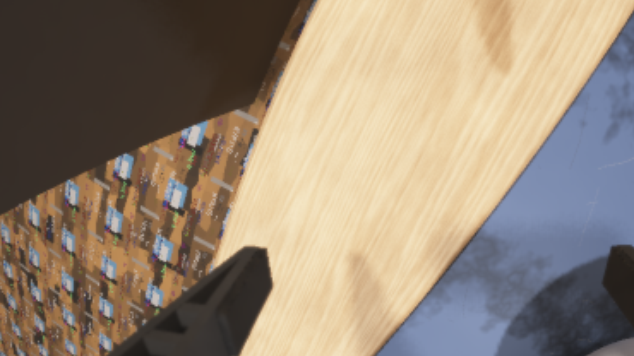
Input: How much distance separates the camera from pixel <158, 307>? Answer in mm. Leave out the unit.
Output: 1444
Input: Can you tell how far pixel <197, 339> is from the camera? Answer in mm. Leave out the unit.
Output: 69
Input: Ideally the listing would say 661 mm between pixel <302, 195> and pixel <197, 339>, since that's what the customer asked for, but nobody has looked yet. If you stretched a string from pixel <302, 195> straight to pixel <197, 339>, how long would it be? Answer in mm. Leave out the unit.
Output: 109
